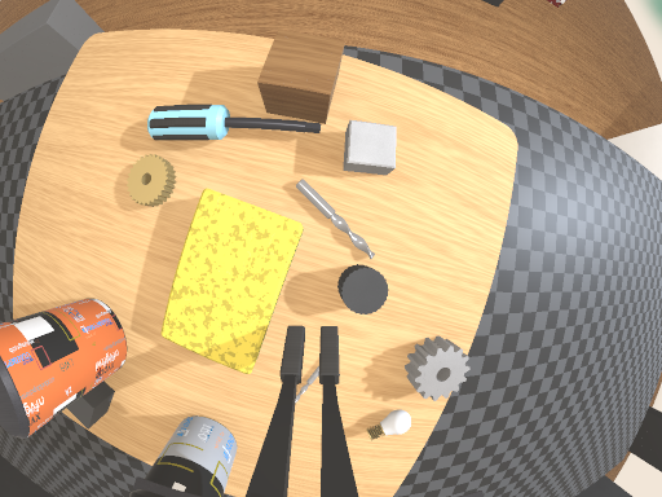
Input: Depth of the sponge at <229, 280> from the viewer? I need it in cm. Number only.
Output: 15.9
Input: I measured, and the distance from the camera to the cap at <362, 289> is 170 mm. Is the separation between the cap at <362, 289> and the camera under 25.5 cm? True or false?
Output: True.
